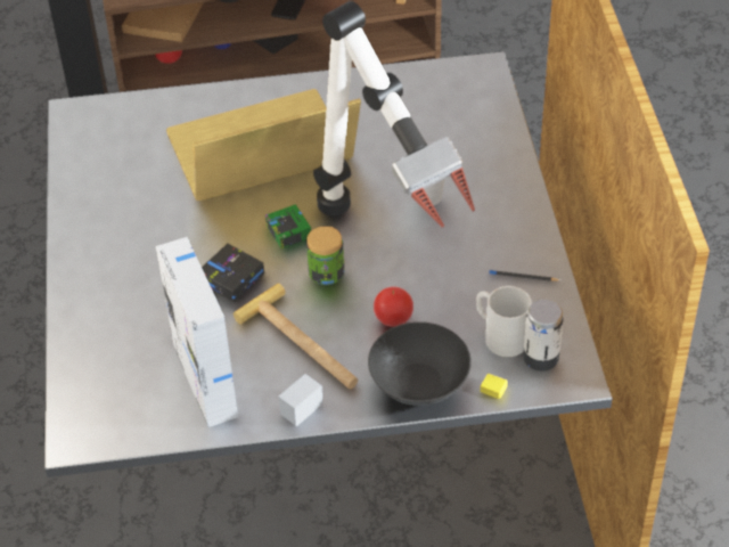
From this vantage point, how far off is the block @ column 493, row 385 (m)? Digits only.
2.81

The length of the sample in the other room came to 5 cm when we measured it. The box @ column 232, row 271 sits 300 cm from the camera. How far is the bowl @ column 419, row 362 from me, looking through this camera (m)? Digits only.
2.87

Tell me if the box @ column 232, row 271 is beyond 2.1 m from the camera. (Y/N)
Y

